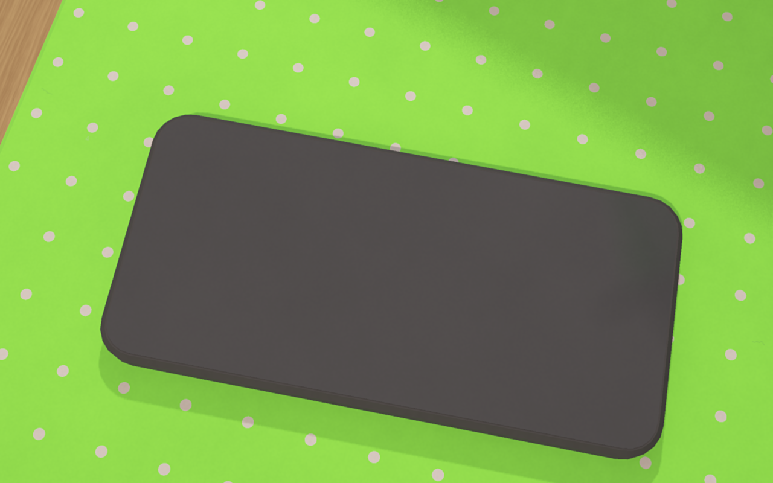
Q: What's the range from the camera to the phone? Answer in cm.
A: 25.1 centimeters.
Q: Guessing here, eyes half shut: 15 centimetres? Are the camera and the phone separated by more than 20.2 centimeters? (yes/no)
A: Yes.
